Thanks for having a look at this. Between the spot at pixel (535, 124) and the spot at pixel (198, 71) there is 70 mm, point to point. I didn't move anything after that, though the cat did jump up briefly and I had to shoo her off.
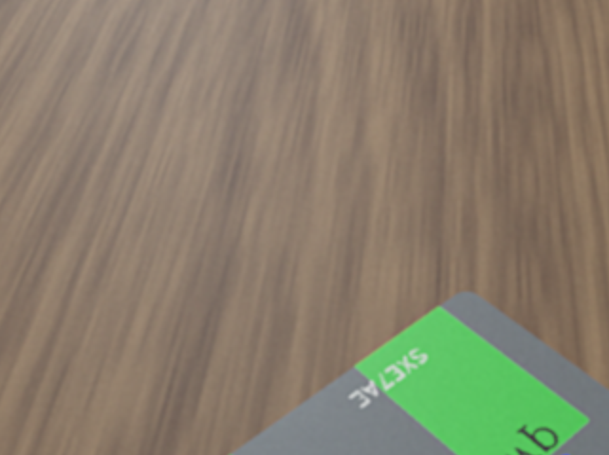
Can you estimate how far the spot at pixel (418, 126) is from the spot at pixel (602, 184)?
37 mm
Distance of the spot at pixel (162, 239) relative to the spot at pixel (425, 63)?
69 mm
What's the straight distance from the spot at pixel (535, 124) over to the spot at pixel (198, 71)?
70 mm
